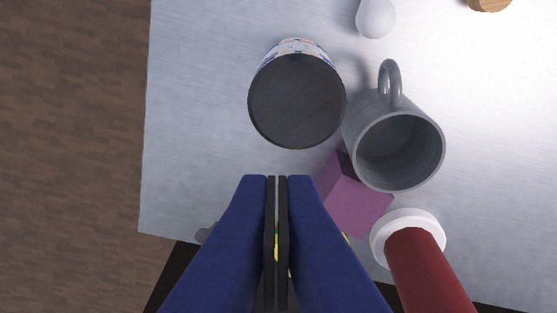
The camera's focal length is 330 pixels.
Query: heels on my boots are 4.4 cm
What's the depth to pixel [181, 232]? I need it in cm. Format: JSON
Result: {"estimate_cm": 43.7}
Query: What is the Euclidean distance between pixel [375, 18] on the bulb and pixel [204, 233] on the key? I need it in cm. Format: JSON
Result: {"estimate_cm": 32.2}
